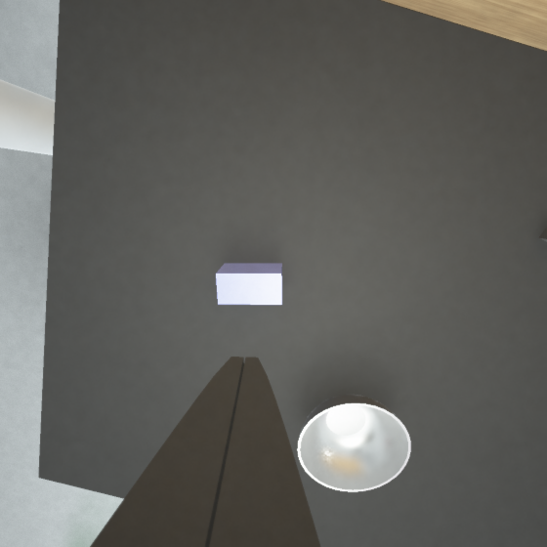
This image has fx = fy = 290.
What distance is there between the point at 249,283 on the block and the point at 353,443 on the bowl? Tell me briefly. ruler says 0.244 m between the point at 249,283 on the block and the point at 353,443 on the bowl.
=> 0.244 m, going by the figure you gave.
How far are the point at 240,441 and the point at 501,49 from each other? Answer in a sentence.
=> I get 0.341 m.
